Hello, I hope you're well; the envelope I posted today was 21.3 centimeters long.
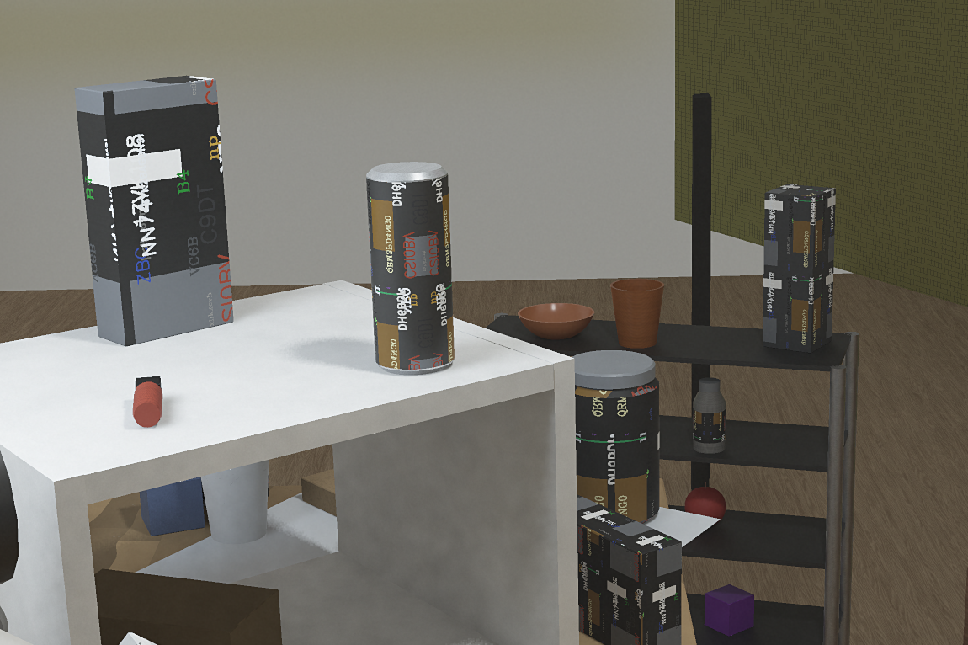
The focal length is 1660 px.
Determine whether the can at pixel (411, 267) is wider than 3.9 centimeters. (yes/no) Yes.
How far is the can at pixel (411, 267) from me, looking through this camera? 106.9 centimeters.
